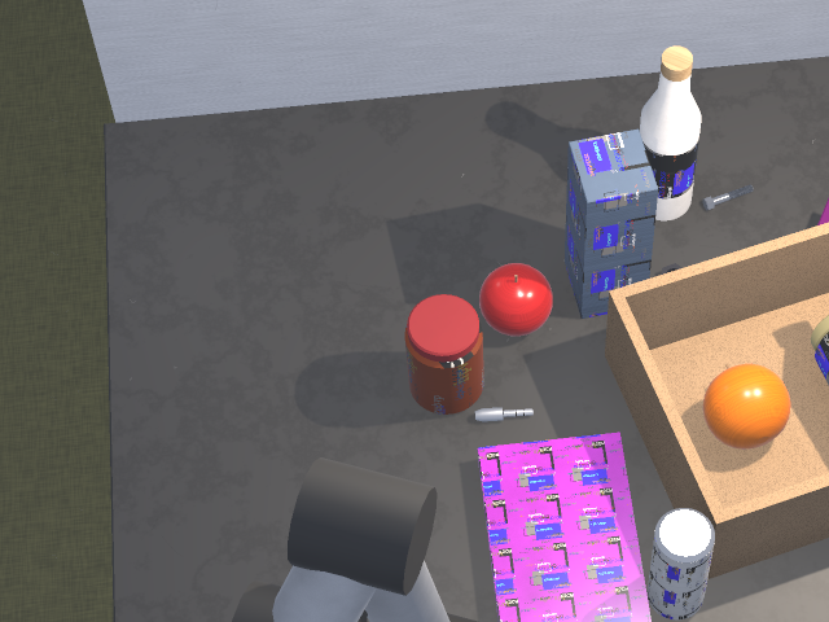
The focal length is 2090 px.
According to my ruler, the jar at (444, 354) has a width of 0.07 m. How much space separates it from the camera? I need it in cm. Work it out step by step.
Physical size ≈ 7.0 cm (as stated)
Endpoints: (407, 355), (482, 353)
Size in pixels = √((482 - 407)² + (355 - 353)²) = 75 px
Distance = focal length × physical size / size in pixels = 2090 × 7.0 / 75 = 195.1 cm
